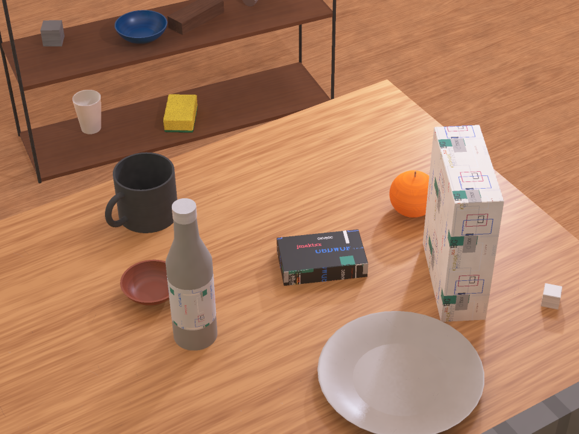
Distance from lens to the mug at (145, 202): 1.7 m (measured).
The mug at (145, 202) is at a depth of 1.7 m.
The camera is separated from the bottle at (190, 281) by 1.47 m.
